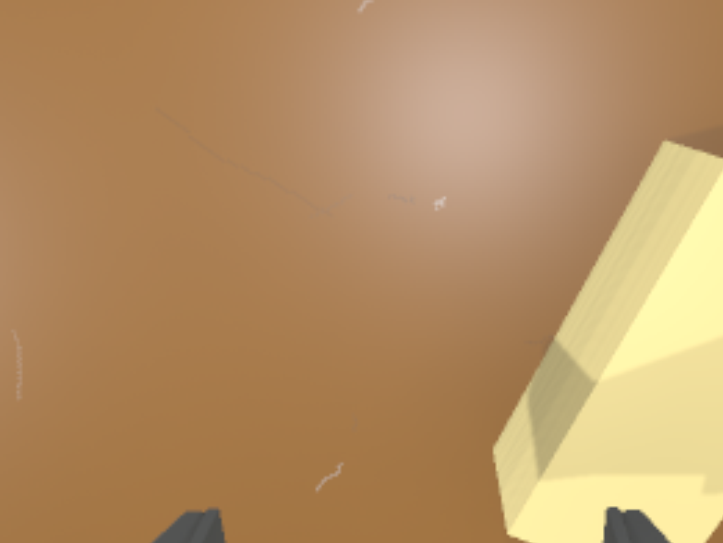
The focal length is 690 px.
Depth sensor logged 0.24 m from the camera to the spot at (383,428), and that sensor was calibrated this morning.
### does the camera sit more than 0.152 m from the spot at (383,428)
yes

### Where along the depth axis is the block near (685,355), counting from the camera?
0.172 m

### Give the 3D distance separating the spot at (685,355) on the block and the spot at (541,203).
0.066 m

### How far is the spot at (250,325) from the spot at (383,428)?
0.058 m

